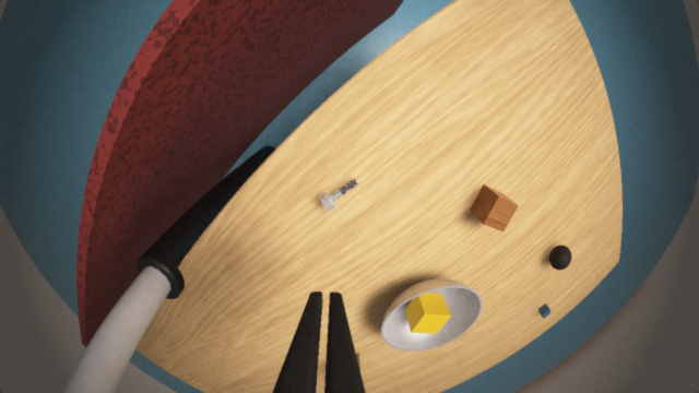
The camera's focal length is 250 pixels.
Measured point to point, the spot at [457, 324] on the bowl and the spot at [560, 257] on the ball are 203mm apart.
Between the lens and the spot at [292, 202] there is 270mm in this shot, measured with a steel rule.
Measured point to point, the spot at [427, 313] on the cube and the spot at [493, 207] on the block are 158mm apart.
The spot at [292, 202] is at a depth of 270mm.
